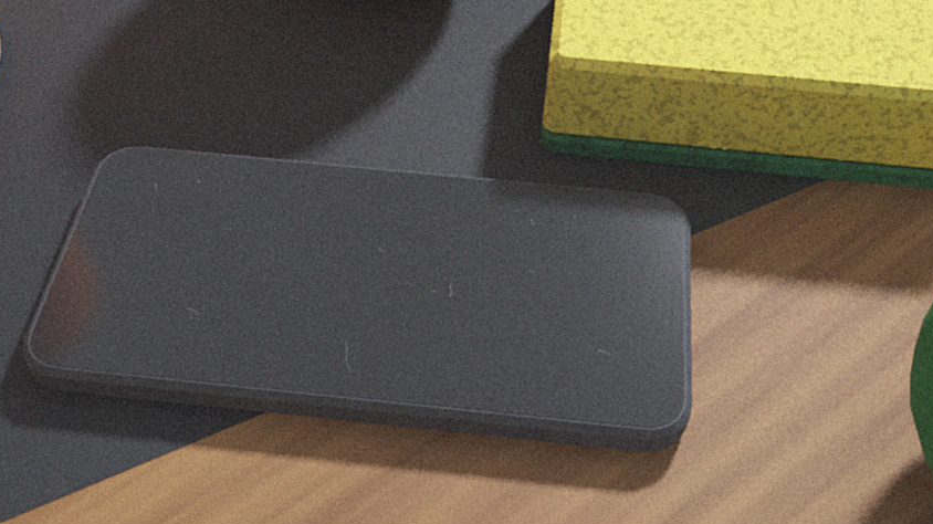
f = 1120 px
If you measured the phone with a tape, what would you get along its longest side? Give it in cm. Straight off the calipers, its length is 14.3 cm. 14.3 cm
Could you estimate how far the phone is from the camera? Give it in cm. 24.9 cm
